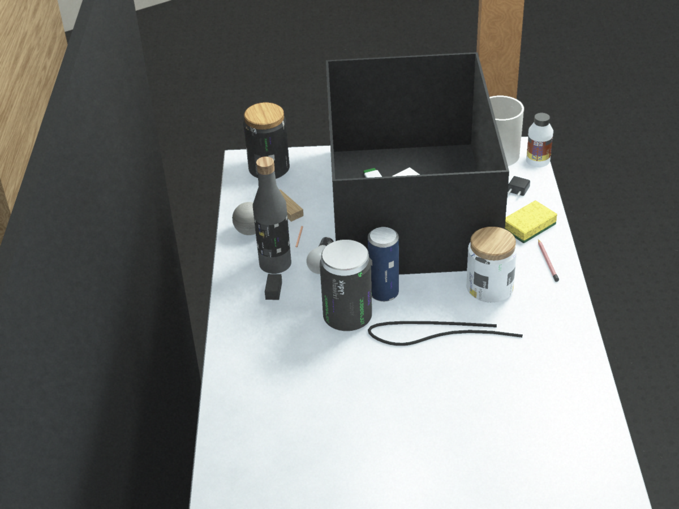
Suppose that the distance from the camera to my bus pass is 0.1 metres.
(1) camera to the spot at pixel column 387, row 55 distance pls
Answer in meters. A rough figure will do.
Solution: 4.3 metres.
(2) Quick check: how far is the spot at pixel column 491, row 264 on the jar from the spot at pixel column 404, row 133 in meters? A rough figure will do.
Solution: 0.5 metres.
